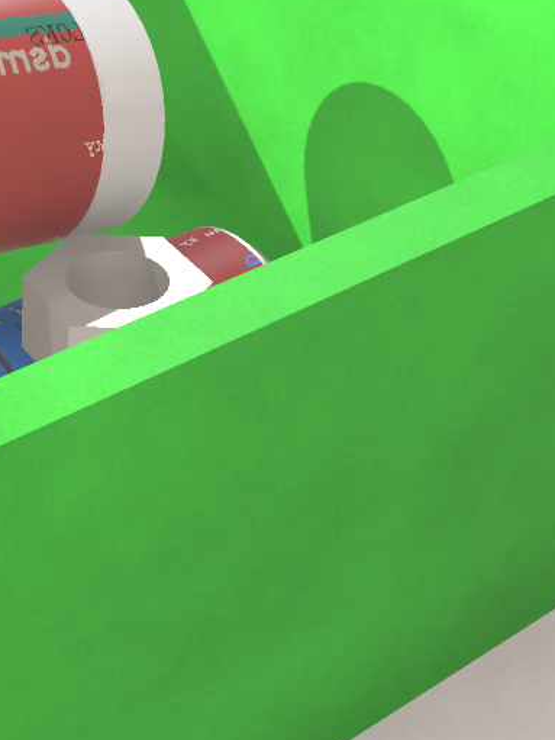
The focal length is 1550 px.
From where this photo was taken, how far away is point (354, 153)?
Around 39 centimetres.
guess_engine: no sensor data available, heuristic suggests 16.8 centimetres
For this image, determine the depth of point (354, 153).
Roughly 39 centimetres from the viewpoint.
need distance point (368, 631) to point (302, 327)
It's about 8.8 centimetres.
